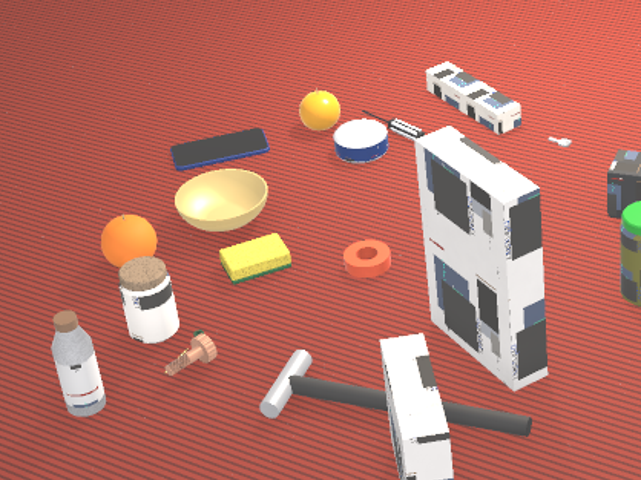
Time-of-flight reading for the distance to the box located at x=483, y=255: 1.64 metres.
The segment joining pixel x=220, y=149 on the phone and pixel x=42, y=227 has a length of 0.26 metres.
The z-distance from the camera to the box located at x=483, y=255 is 1.64 metres.
